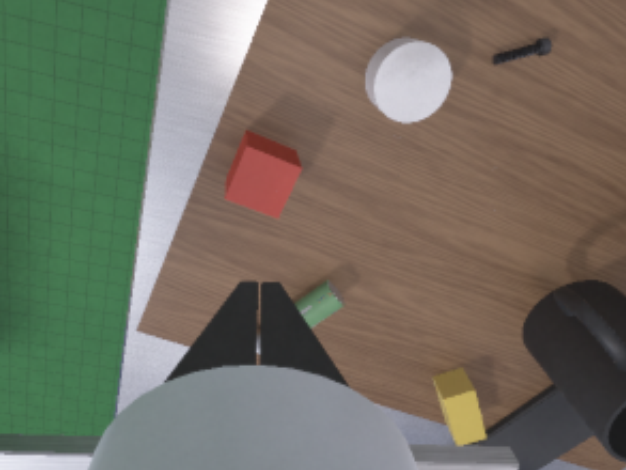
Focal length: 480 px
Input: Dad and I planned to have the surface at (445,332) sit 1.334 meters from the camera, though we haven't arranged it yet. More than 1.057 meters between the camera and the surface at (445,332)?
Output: No
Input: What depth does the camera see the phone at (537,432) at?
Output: 0.431 meters
